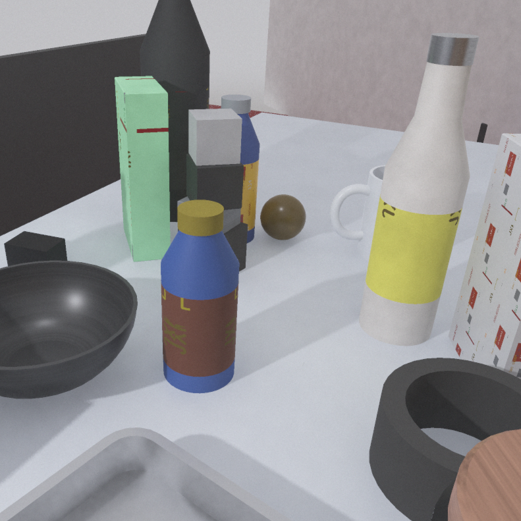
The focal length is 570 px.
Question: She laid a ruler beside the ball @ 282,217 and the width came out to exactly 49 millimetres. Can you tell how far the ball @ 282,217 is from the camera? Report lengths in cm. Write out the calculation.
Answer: True size = 4.9 cm (given)
Opposite edges: (260, 217), (305, 217)
Size in the image = 305 - 260 = 45 px
Depth = focal length * true size / size in the image = 570 * 4.9 / 45 = 62.1 cm
